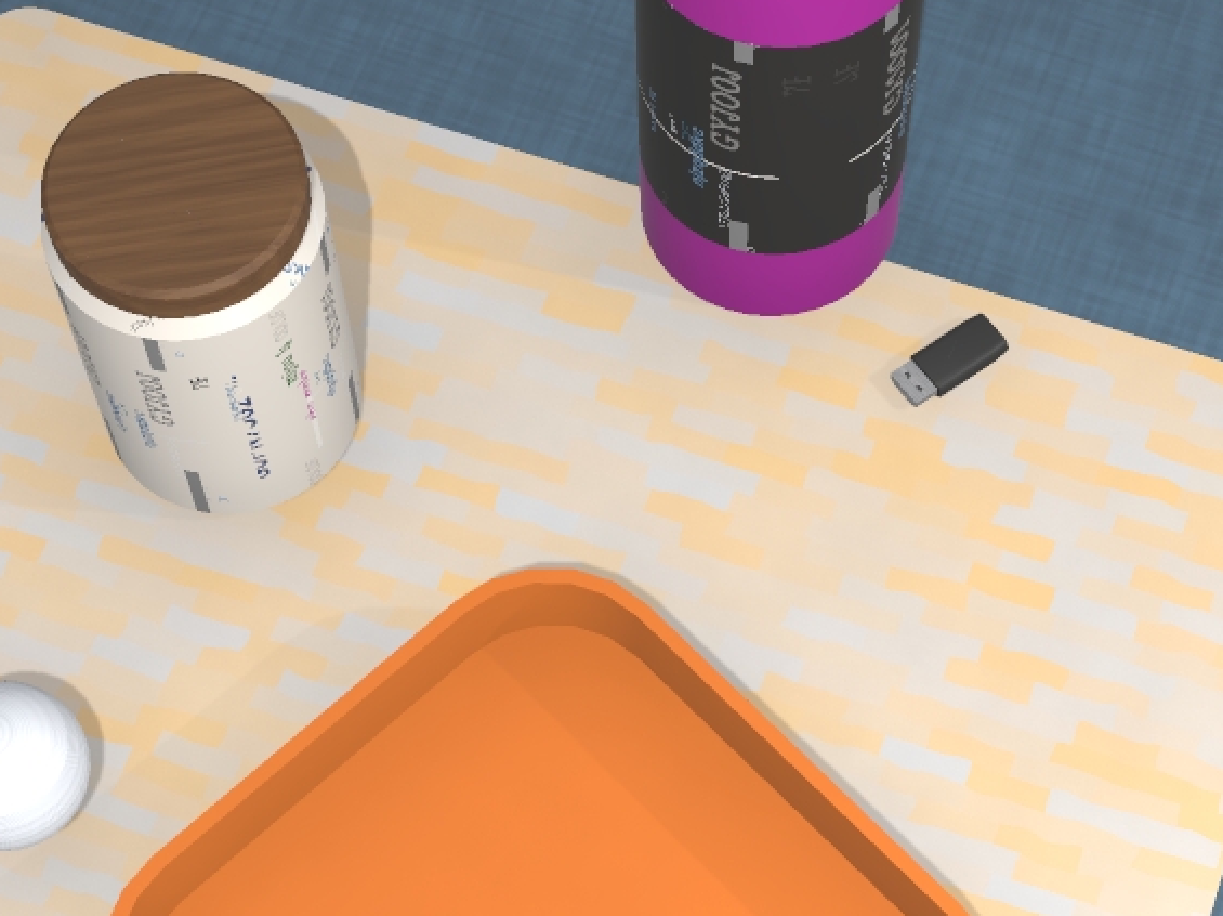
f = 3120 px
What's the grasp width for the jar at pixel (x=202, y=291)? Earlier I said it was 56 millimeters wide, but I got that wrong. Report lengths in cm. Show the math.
Depth ≈ 91.9 cm
Endpoints: (69, 326), (336, 259)
Size in the image = √((336 − 69)² + (326 − 259)²) = 275 px
Actual size = depth × size in the image / focal length = 91.9 × 275 / 3120 = 8.1 cm
